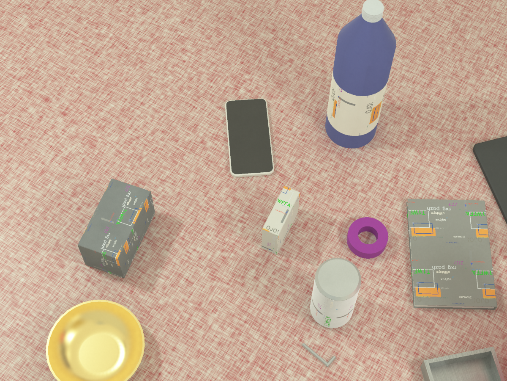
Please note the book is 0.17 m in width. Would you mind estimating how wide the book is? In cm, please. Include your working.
True size = 17.0 cm, as given
No estimate is needed, so the answer is 17.0 cm.
